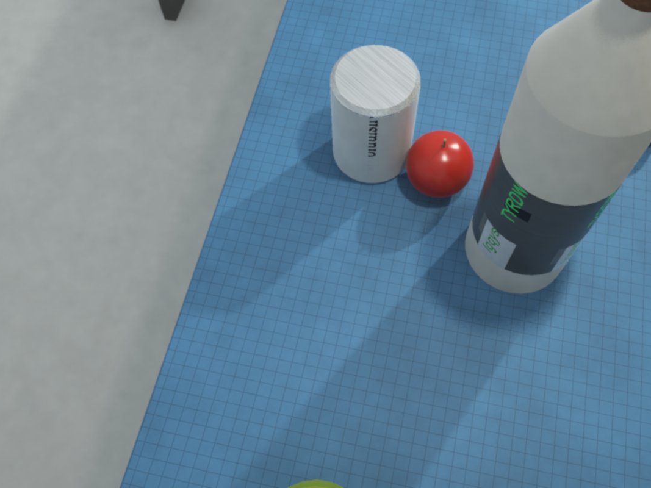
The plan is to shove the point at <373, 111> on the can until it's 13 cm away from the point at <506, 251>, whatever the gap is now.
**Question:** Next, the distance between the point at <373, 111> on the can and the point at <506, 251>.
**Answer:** about 15.1 cm

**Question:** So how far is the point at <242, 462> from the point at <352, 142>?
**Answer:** about 27.5 cm

